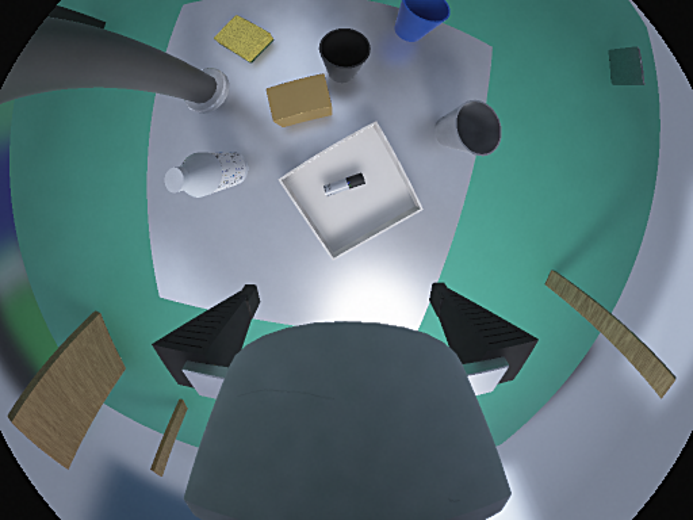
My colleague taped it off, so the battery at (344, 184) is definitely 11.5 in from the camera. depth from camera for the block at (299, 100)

8.4 in.

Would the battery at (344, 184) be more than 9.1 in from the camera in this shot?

Yep.

